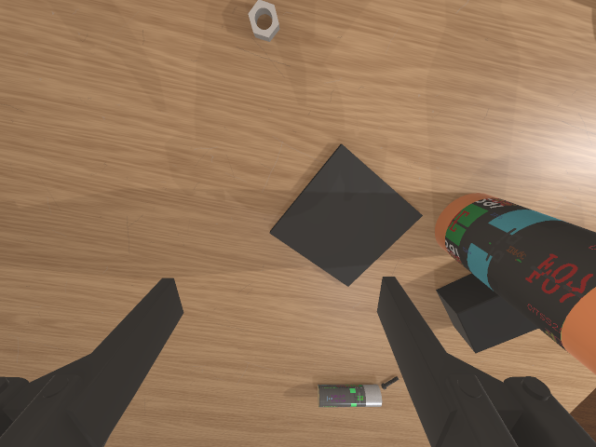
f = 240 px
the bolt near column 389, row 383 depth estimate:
27.2 cm
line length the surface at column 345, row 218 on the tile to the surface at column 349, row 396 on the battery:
20.9 cm
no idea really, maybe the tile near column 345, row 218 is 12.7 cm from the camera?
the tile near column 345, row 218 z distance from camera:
19.2 cm
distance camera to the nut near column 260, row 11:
14 cm
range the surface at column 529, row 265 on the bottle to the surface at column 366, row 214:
9.9 cm
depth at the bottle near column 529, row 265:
12.3 cm
